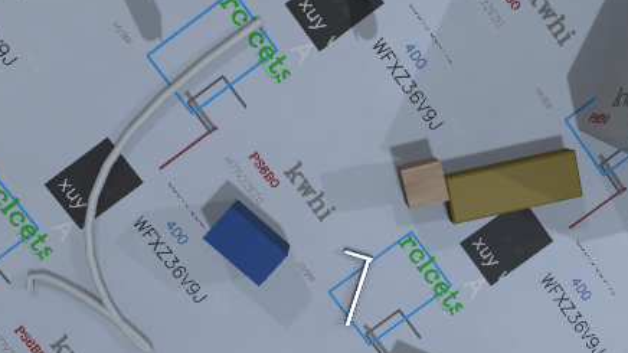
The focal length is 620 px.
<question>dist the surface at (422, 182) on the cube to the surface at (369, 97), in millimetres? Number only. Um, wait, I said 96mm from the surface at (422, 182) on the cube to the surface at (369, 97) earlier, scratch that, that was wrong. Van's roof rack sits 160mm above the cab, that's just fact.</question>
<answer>59</answer>
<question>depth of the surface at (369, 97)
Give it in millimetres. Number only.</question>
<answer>357</answer>
